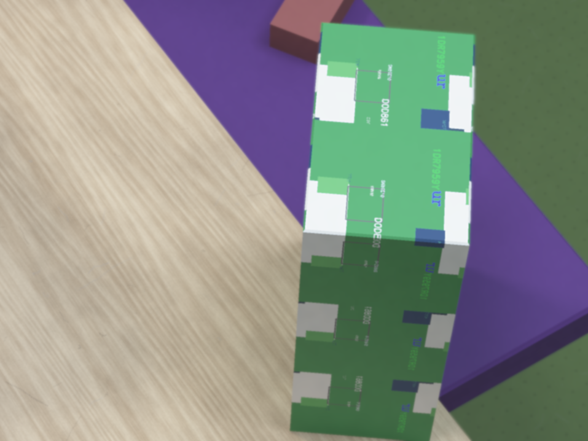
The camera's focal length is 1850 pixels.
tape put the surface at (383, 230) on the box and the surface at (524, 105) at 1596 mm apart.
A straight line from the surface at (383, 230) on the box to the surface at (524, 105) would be 1596 mm long.
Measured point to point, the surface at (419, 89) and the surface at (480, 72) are 1566 mm apart.
